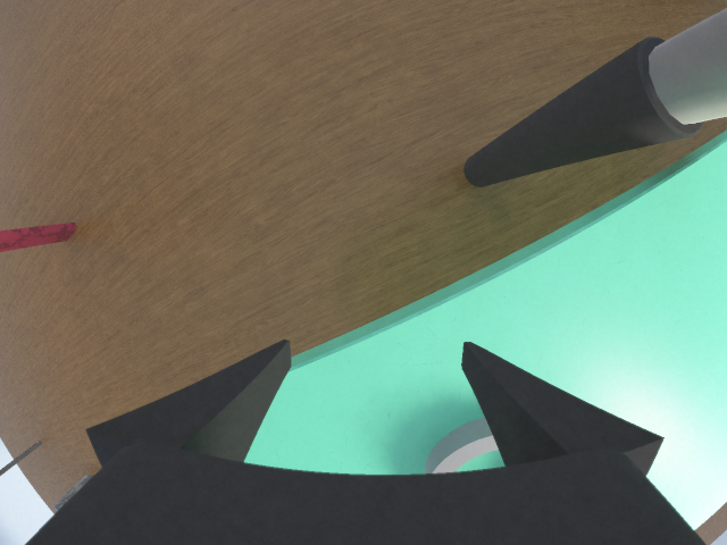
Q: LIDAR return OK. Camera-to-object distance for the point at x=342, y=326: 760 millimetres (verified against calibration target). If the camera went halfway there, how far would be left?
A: 380 millimetres.
